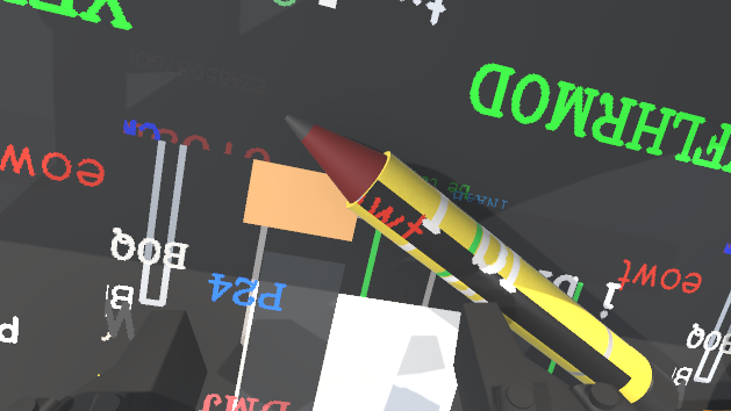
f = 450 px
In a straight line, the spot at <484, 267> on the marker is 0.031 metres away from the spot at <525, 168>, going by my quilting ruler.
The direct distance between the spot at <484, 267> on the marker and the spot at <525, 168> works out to 0.031 metres.
